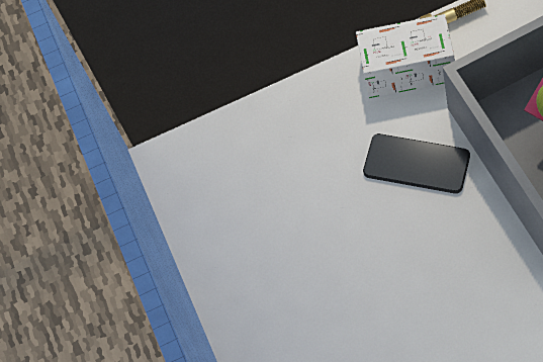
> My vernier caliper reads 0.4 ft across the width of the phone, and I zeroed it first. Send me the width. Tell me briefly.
The span of the phone from edge to edge is 0.4 ft.
